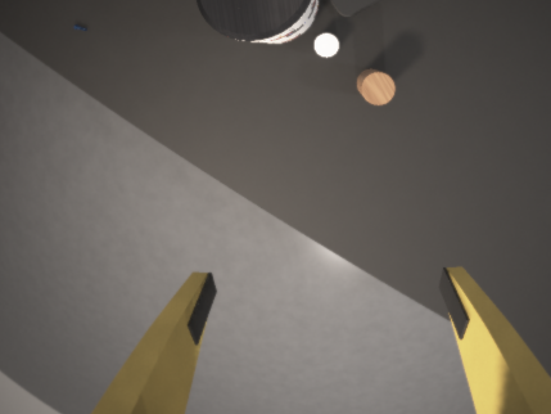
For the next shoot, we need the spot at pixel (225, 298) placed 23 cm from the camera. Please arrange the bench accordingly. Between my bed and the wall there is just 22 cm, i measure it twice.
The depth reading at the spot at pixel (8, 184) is 143 cm.
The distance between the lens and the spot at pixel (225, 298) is 154 cm.
